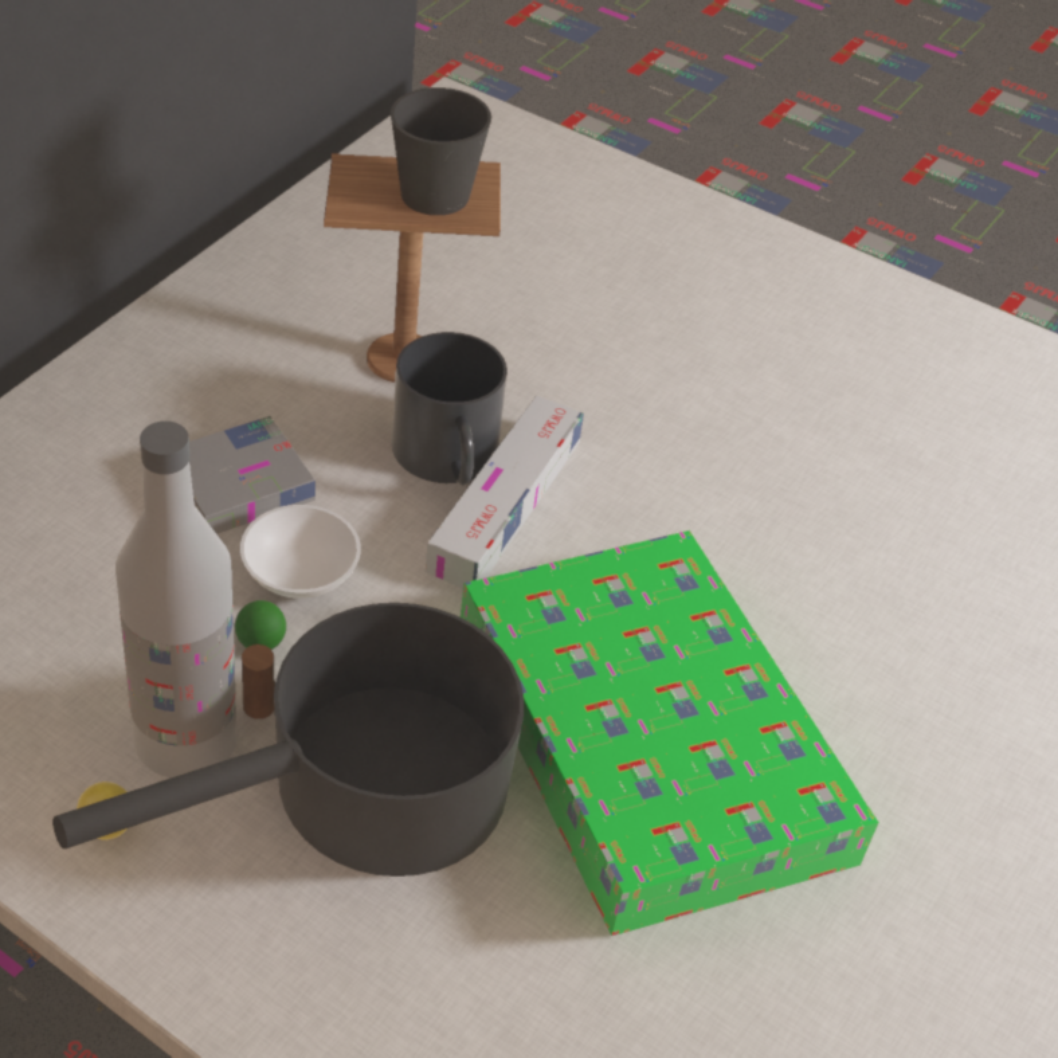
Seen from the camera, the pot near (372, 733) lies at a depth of 1.28 metres.
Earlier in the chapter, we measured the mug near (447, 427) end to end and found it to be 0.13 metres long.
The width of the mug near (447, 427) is 0.09 metres.
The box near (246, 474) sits 1.45 metres from the camera.
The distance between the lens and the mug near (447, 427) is 1.43 metres.
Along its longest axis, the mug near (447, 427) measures 0.13 metres.
